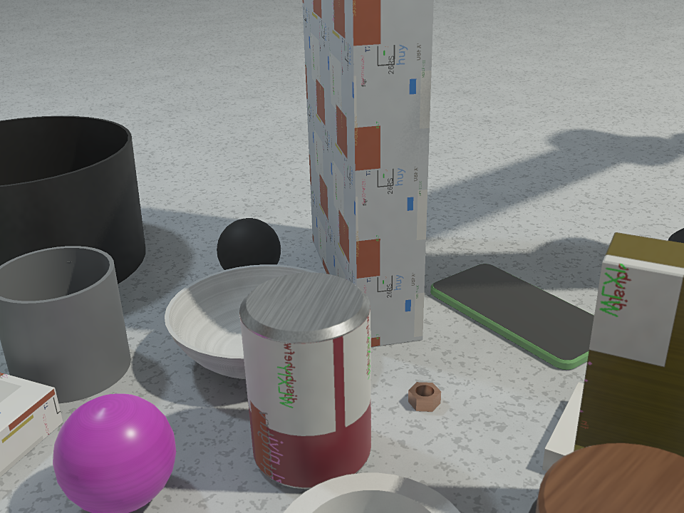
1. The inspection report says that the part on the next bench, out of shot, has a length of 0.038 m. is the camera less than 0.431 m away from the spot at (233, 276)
no
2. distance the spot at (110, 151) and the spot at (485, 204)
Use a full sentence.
Between the spot at (110, 151) and the spot at (485, 204), the distance is 0.398 m.
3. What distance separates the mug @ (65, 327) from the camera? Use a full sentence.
The range from the camera to the mug @ (65, 327) is 0.496 m.
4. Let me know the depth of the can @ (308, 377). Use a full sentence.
The can @ (308, 377) sits 0.4 m from the camera.
